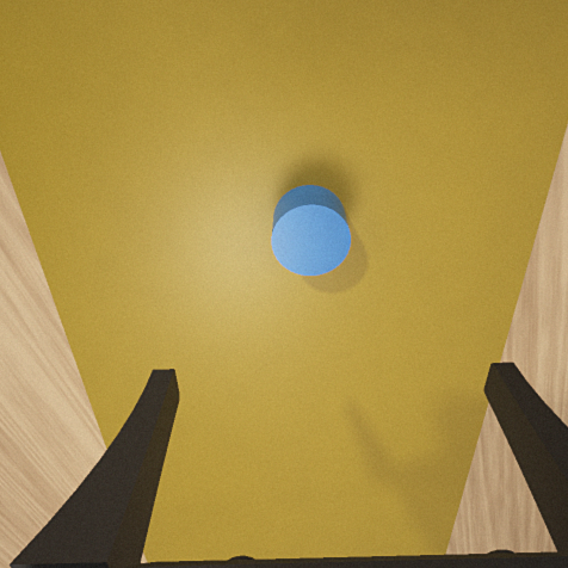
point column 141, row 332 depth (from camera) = 25.6 cm
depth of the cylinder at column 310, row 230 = 19.5 cm
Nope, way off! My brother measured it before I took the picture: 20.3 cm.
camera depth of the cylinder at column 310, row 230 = 20.3 cm
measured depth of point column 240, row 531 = 37.6 cm
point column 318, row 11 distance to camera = 17.8 cm
